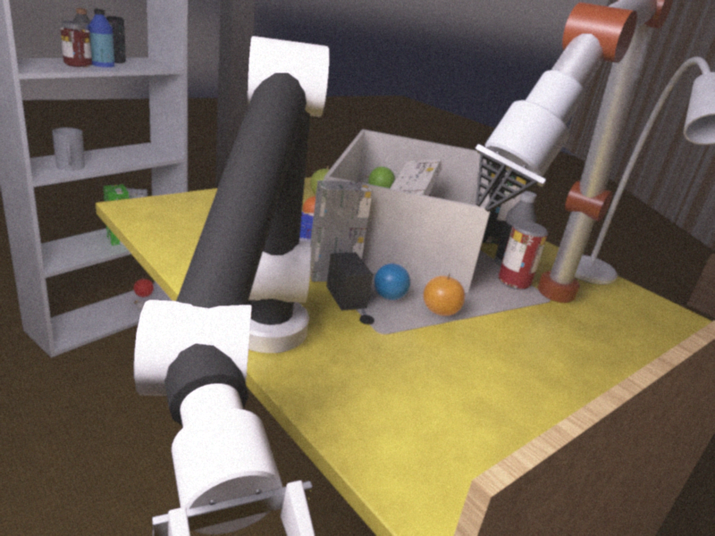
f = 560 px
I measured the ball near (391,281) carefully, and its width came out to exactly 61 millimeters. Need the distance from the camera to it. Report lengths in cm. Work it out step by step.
Actual size = 6.1 cm (given)
Opposite edges: (379, 269), (404, 294)
Apparent size = √((404 - 379)² + (294 - 269)²) = 35 px
Distance from the camera = focal length · actual size / apparent size = 560 · 6.1 / 35 = 97.6 cm
